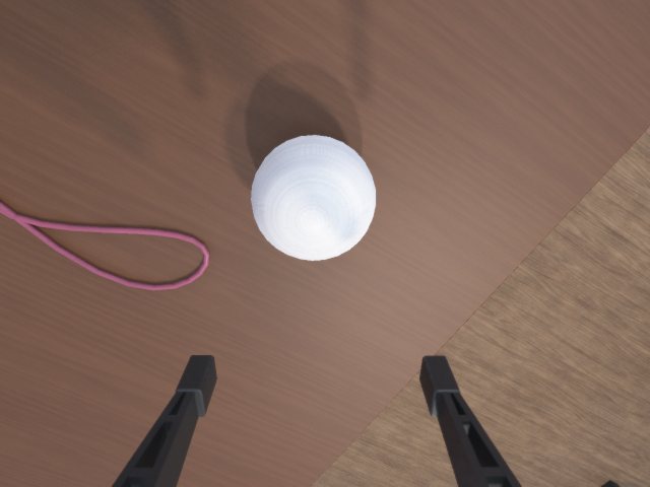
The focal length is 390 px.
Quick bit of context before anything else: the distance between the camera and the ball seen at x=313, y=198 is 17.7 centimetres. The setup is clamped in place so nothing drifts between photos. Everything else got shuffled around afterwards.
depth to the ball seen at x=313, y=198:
17.7 centimetres
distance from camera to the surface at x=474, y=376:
145.8 centimetres
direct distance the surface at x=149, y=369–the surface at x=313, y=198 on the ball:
21.8 centimetres
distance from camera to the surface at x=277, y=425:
33 centimetres
